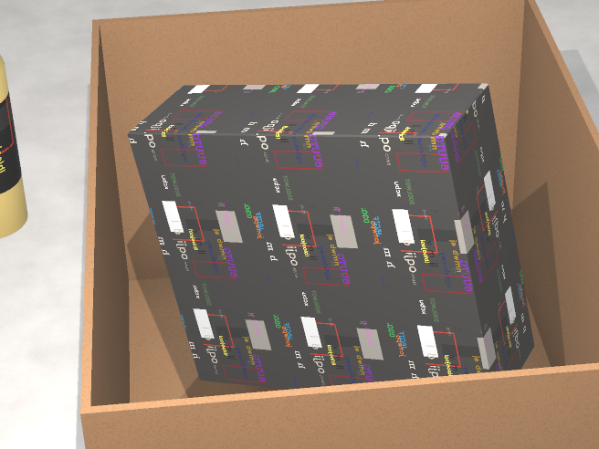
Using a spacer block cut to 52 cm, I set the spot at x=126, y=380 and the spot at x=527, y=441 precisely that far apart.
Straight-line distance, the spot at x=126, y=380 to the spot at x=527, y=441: 52 cm.
